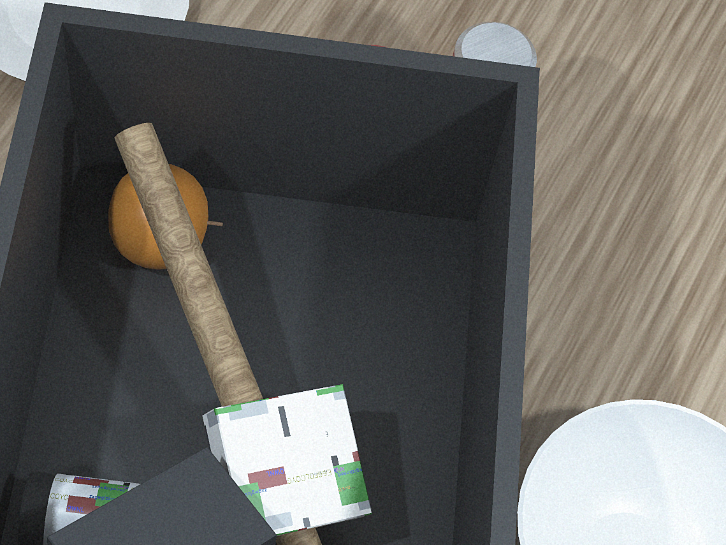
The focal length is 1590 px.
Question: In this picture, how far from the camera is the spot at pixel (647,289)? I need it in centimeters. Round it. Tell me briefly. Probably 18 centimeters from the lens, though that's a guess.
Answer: Estimated at 109 centimeters.

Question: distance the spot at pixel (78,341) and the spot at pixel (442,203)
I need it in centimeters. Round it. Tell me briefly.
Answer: Close to 26 centimeters.

